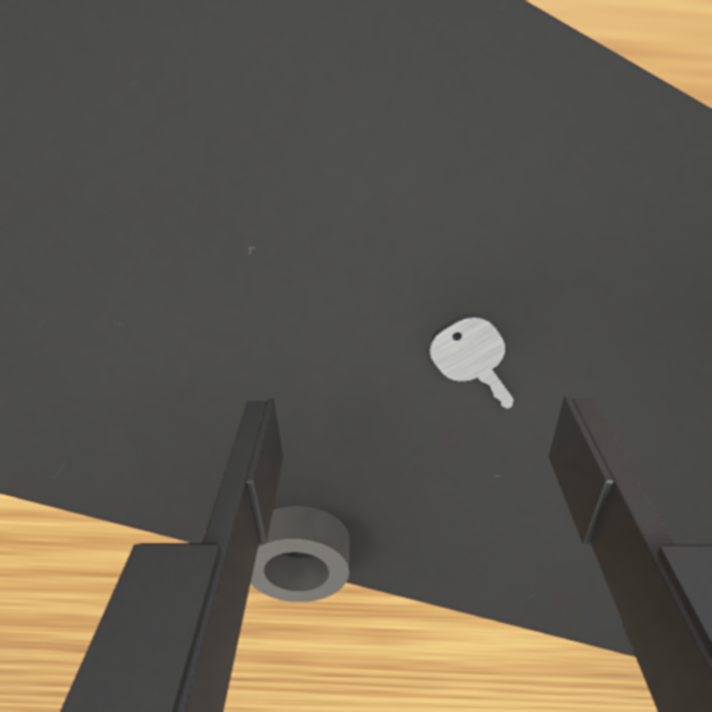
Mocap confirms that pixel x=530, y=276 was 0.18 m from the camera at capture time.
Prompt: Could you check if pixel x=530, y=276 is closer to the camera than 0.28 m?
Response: yes

